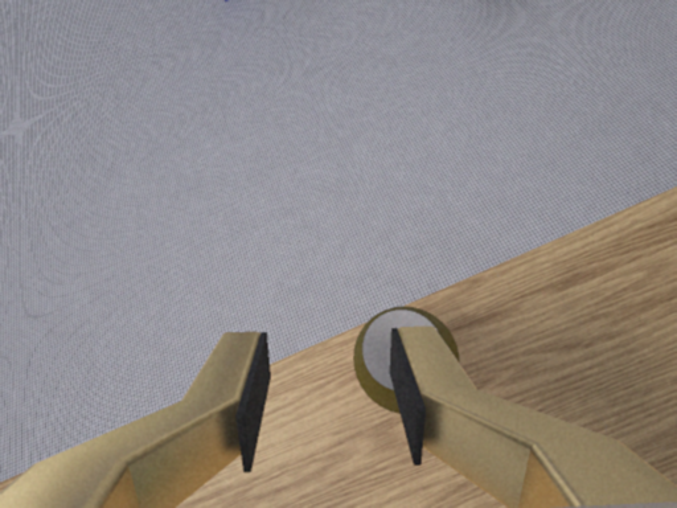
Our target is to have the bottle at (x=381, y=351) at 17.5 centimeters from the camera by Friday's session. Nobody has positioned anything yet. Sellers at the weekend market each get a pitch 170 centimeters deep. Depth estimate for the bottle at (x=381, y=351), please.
14.1 centimeters
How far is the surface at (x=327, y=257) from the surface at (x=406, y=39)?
103.4 centimeters
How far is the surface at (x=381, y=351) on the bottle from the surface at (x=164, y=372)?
131.4 centimeters
